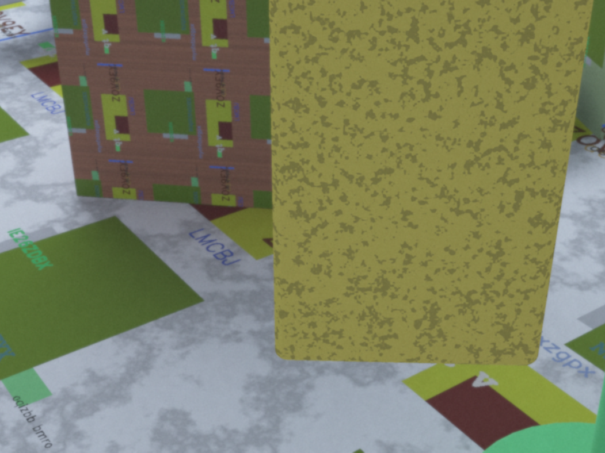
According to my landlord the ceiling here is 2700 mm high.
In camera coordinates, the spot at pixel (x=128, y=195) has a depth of 767 mm.
